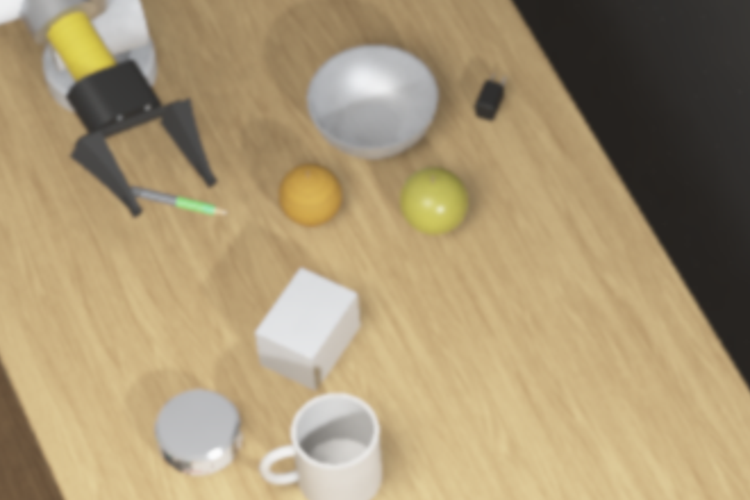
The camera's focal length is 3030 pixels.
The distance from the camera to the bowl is 329 centimetres.
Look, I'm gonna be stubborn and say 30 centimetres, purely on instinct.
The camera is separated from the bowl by 329 centimetres.
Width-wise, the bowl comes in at 14 centimetres.
